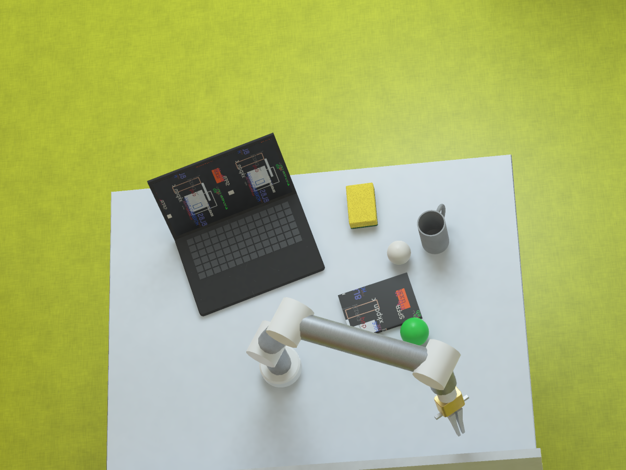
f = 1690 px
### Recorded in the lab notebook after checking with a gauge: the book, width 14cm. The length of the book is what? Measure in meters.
0.2 m.

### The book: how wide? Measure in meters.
0.14 m.

